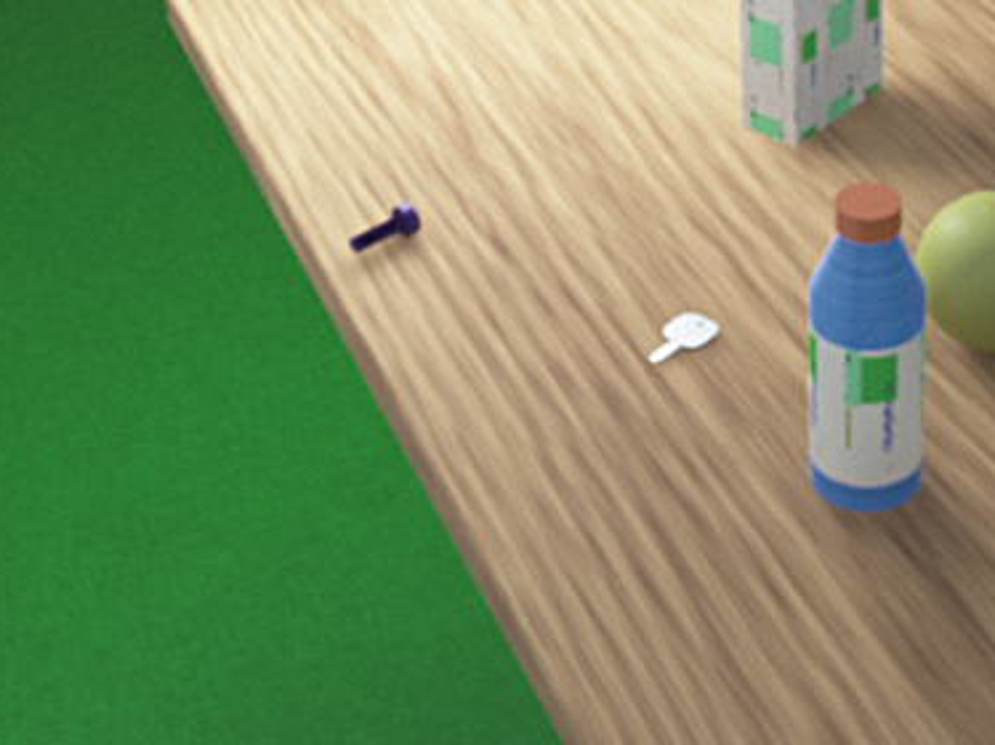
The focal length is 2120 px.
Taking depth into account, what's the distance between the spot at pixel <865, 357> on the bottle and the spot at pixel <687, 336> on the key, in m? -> I'd say 0.181 m.
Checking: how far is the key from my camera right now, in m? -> Looks like 1.104 m.
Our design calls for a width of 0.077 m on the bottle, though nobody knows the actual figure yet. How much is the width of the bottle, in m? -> Close to 0.051 m.
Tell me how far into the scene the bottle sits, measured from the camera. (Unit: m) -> The camera is 0.943 m from the bottle.
